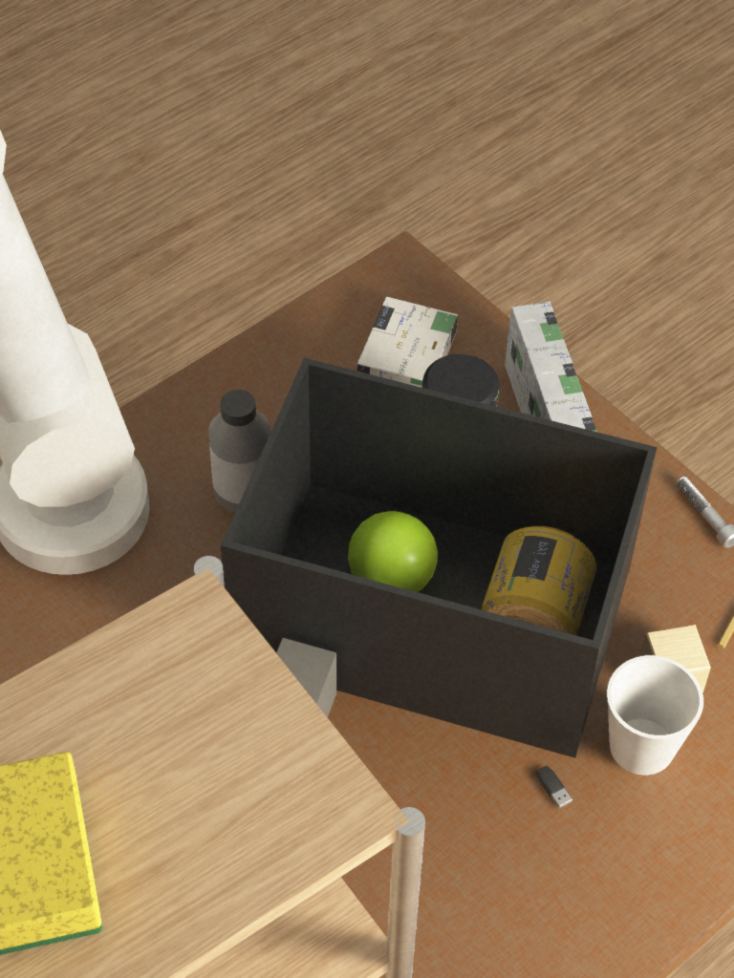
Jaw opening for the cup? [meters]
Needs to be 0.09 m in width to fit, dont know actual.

0.07 m

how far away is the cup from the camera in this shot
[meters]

1.56 m

